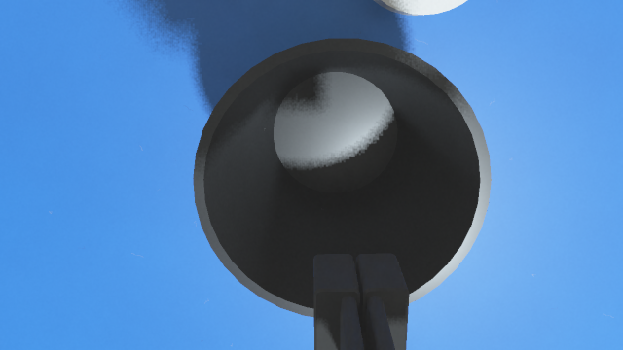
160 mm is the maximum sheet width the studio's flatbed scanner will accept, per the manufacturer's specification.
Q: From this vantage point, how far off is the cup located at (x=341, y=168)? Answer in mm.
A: It's 211 mm away.
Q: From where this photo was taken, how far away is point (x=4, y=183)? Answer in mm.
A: Approximately 221 mm.
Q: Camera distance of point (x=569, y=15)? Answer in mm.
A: I'd estimate 194 mm.
